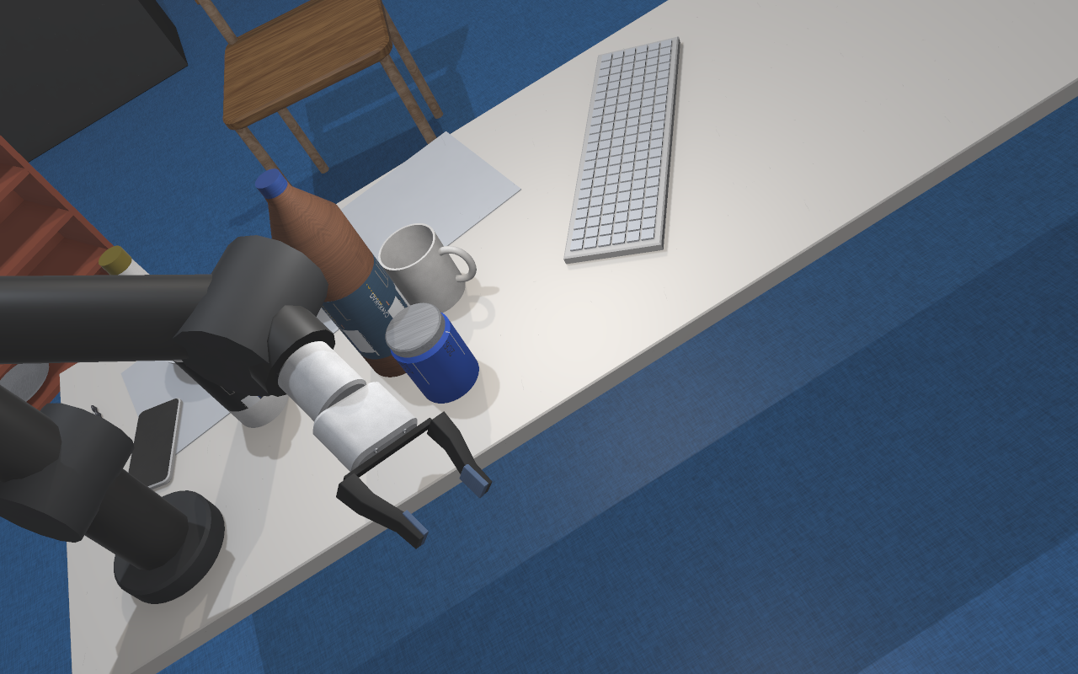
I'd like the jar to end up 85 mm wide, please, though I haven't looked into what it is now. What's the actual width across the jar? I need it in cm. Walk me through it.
Depth ≈ 105.0 cm
Edge pixels: (407, 372), (457, 333)
Size in pixels = √((457 − 407)² + (372 − 333)²) = 63 px
Focal length ≈ 900 px
Real size = depth × size in pixels ÷ focal length = 105.0 × 63 ÷ 900 = 7.3 cm
